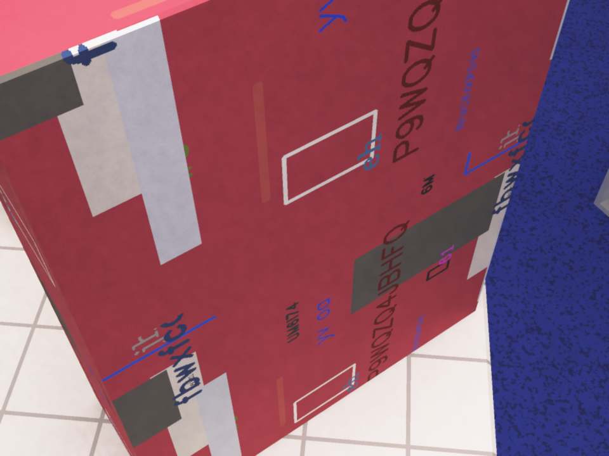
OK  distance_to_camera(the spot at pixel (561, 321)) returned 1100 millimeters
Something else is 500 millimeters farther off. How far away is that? Going by the figure you gave, it's 1600 millimeters.
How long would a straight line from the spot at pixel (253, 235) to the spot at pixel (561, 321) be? 1031 millimeters
